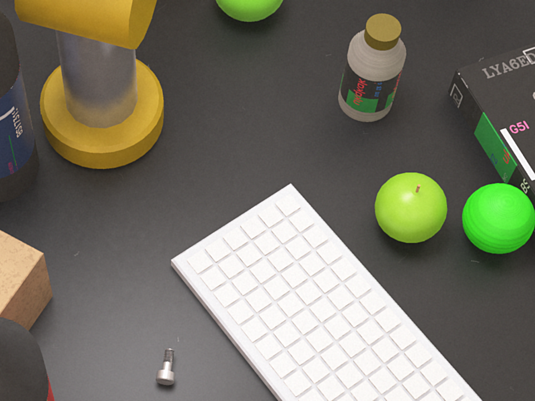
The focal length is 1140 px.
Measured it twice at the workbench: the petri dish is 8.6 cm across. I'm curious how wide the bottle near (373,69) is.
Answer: 4.9 cm
